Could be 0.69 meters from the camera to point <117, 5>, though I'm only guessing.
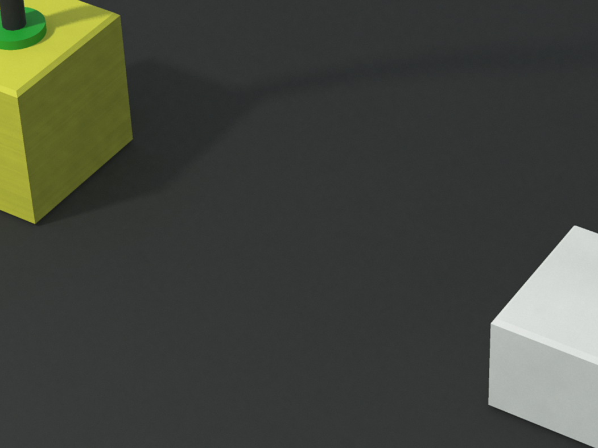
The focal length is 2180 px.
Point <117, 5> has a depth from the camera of 1.2 meters.
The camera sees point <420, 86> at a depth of 1.13 meters.
